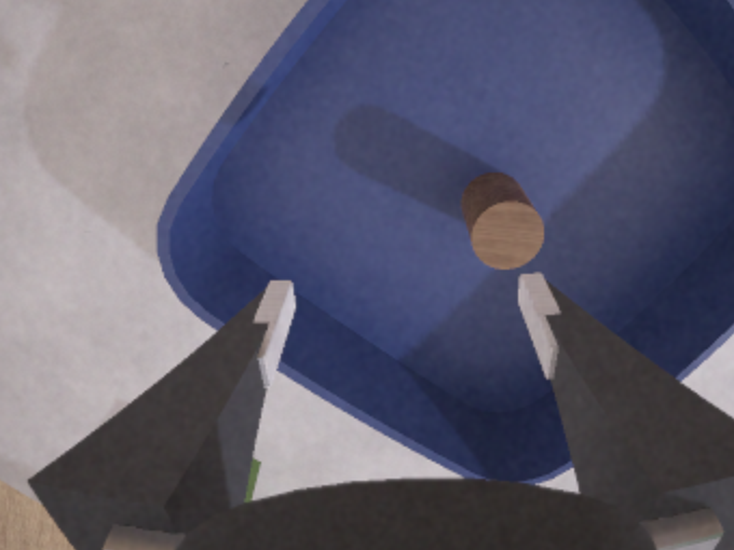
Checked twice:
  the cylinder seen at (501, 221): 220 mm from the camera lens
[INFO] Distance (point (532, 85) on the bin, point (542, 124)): 20 mm
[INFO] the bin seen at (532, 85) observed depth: 229 mm
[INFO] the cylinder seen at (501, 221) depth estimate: 220 mm
